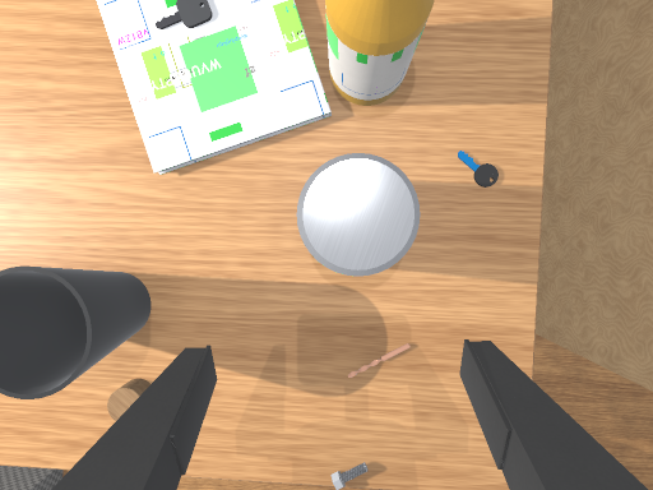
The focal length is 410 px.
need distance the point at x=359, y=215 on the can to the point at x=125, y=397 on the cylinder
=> 25.2 centimeters
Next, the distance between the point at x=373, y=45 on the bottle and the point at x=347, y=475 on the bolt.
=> 33.1 centimeters
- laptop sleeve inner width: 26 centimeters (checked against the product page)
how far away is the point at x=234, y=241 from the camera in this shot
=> 35.4 centimeters
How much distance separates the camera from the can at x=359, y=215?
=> 24 centimeters
